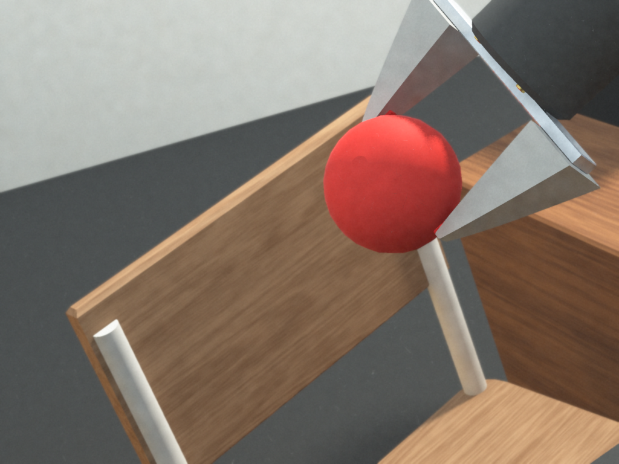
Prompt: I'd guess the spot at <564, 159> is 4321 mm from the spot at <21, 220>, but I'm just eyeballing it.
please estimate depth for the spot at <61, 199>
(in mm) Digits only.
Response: 3719

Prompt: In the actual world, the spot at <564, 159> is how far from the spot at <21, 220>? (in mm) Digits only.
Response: 3238

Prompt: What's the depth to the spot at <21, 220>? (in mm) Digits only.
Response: 3687

